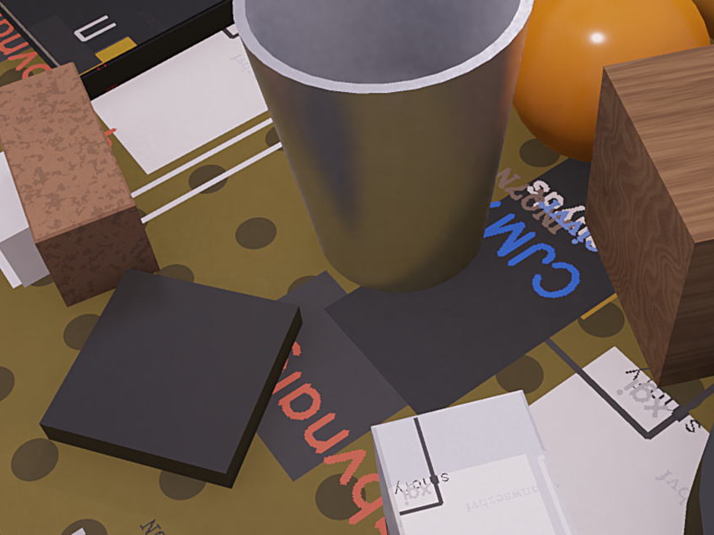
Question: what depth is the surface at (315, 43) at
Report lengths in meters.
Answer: 0.303

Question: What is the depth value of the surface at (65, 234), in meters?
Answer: 0.302

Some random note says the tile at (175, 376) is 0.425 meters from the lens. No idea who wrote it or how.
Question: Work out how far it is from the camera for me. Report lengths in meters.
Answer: 0.295

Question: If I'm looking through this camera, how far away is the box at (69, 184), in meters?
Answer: 0.312

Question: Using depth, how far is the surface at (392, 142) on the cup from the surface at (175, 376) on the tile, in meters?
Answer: 0.094

